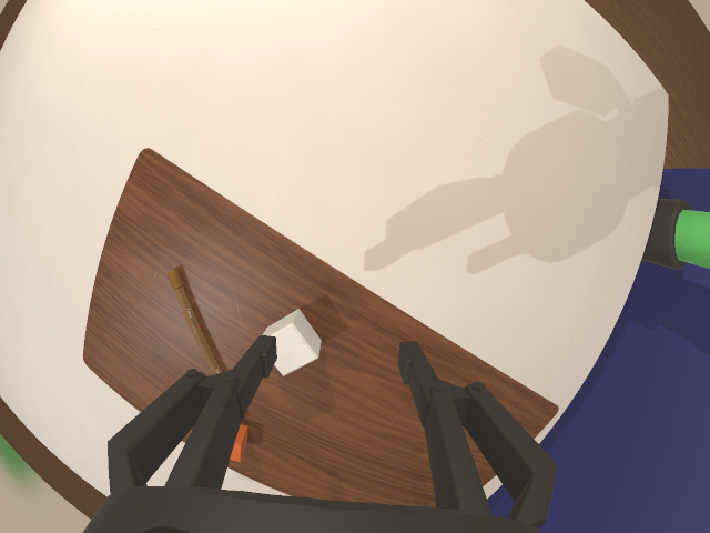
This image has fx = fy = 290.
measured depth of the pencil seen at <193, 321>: 20.3cm
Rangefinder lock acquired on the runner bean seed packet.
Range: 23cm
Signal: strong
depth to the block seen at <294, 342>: 18.4cm
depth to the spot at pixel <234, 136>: 18.5cm
